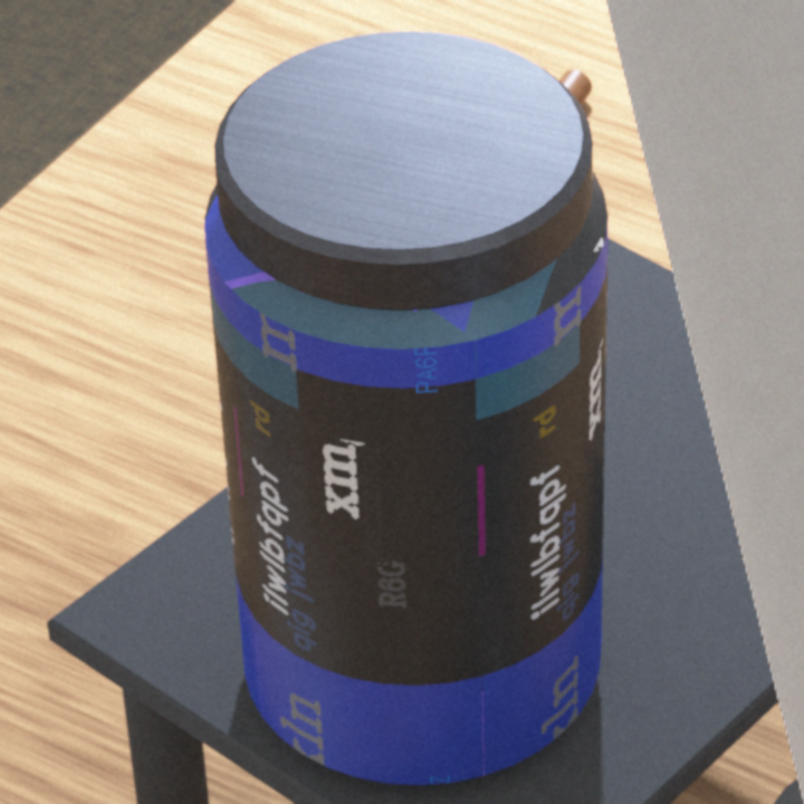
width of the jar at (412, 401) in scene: 7.7 cm.
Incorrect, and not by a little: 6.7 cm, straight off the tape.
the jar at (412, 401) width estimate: 6.7 cm.
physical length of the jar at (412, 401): 13.9 cm.
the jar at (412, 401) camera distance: 53.4 cm.
